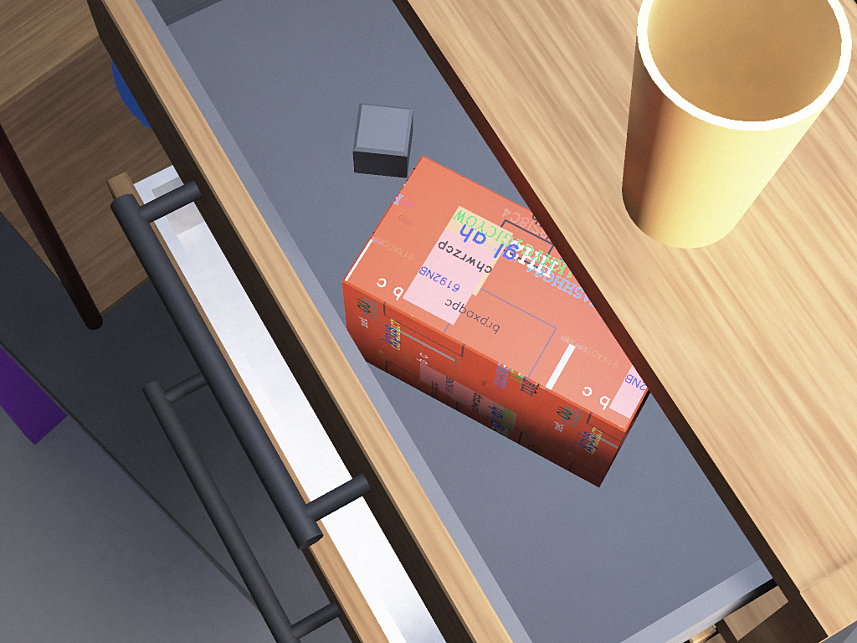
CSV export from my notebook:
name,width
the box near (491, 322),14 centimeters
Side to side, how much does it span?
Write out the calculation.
Actual size ~ 14.0 cm (given)
There's nothing to calculate: the width is 14.0 cm.
